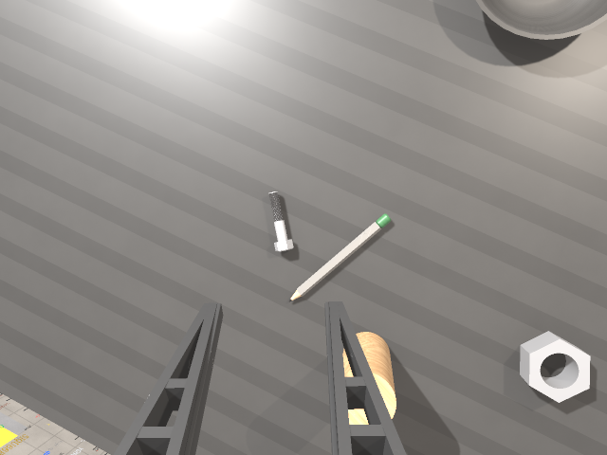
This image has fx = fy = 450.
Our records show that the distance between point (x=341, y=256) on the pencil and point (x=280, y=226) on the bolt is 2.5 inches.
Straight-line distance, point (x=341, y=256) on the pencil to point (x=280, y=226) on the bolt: 2.5 inches.
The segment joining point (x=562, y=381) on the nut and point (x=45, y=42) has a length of 23 inches.
